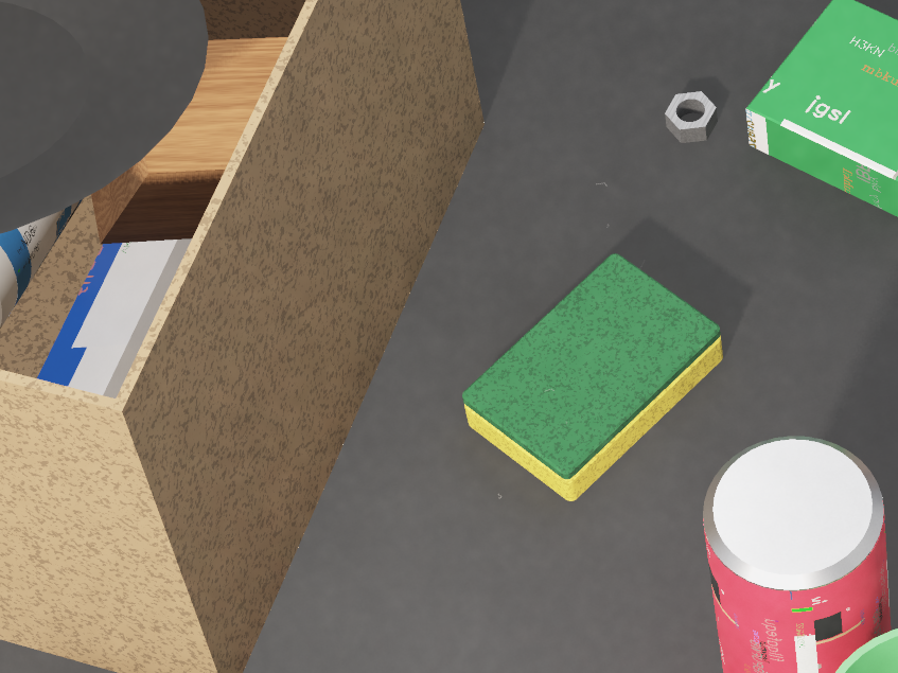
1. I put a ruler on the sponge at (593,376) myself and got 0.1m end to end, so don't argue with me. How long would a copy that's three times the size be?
Going by the figure you gave, it's 0.3m.
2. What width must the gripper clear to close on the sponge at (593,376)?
The span of the sponge at (593,376) from edge to edge is 0.07m.
